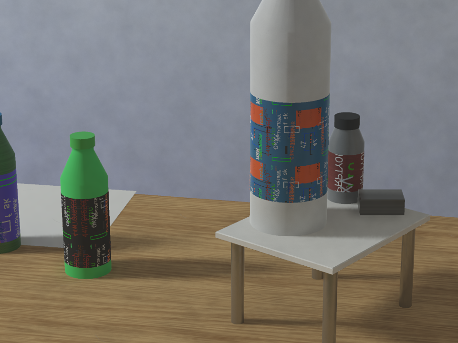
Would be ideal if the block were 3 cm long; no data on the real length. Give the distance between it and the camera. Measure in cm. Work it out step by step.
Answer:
Actual size ~ 5.5 cm
Edge pixels: (357, 202), (404, 202)
Apparent size = 404 - 357 = 47 px
Focal length ~ 1260 px
Depth = focal length * actual size / apparent size = 1260 * 5.5 / 47 = 147.4 cm
